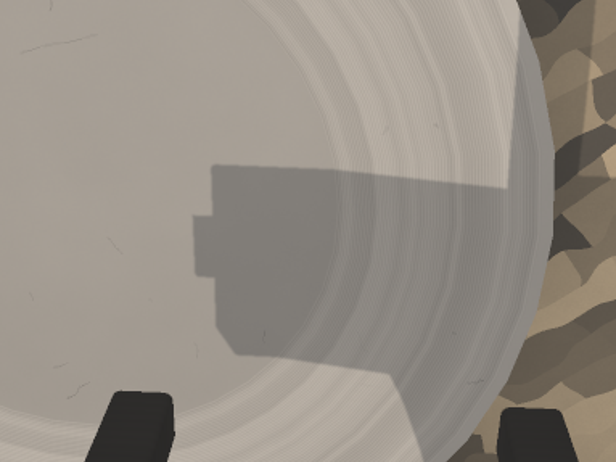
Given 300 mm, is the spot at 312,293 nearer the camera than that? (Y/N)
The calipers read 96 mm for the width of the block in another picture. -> Y.
